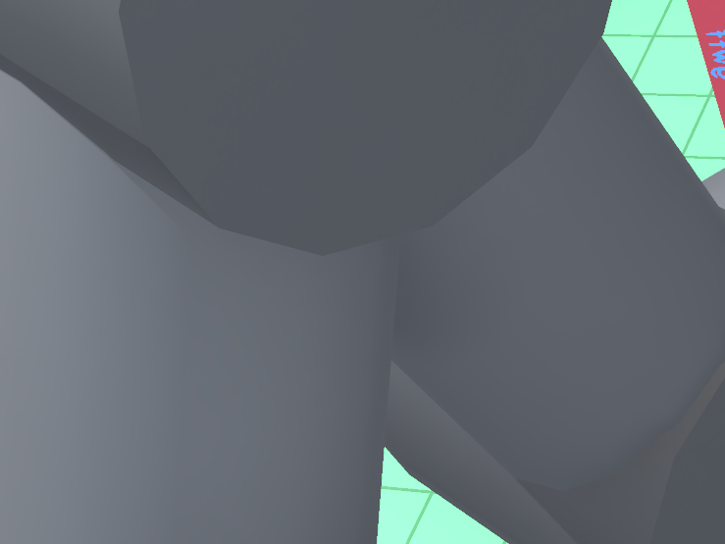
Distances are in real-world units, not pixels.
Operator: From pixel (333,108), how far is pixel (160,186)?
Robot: About 2.8 centimeters.
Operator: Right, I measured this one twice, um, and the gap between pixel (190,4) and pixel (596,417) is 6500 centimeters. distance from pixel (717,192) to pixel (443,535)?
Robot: About 14.7 centimeters.
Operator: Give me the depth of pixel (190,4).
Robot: About 41.2 centimeters.
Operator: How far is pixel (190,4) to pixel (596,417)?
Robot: Roughly 20.7 centimeters. The 6500 centimeters figure must have the wrong number or unit.
